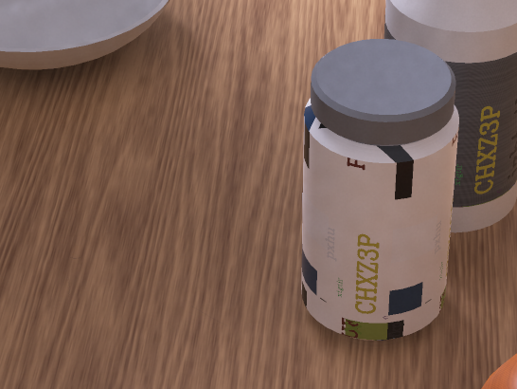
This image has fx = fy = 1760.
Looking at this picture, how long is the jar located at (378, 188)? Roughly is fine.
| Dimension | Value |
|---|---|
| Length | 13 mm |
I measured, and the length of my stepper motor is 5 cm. Roughly 13 cm. The 13 mm figure must have the wrong number or unit.
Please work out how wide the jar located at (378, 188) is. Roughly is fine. 6 cm.
